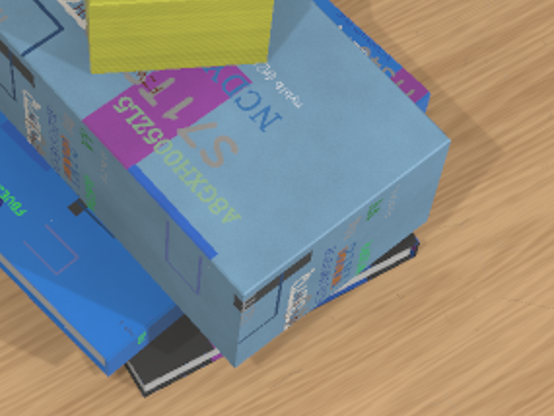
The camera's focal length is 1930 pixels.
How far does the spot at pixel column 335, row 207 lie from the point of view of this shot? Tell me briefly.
Roughly 0.773 meters from the viewpoint.
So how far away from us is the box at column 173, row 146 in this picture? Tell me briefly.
Roughly 0.78 meters from the viewpoint.
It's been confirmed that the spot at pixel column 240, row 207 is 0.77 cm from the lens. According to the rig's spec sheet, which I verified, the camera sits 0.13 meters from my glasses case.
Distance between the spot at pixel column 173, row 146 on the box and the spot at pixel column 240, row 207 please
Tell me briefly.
About 0.038 meters, straight-line.
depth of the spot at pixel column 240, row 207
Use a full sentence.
About 0.77 meters, going by the photo. Is 0.77 cm a typo?
